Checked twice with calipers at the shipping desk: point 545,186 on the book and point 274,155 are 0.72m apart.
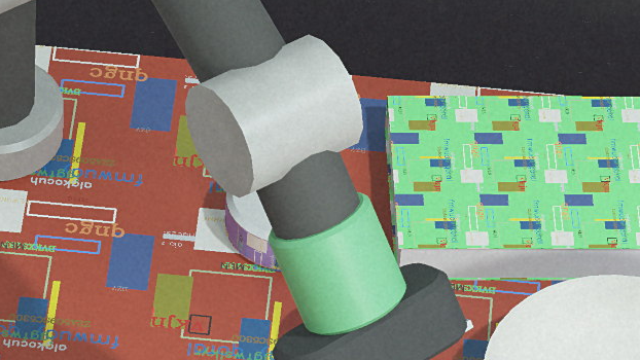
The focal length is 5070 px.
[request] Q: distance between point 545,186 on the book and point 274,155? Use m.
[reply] 0.72m
